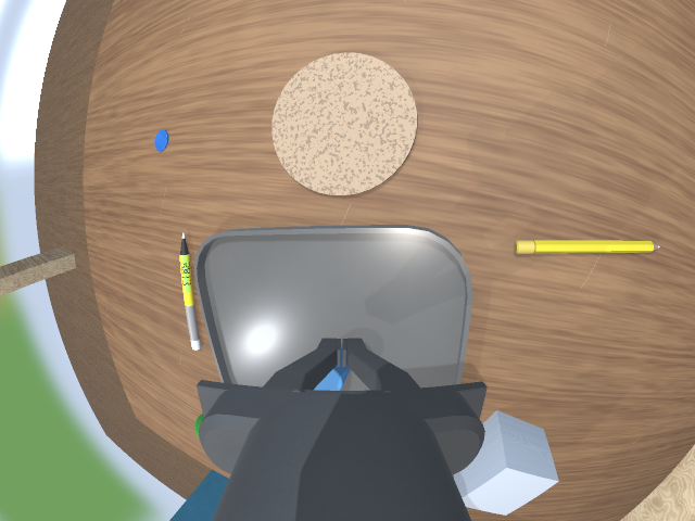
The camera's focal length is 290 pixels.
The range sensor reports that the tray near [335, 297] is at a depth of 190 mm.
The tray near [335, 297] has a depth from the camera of 190 mm.
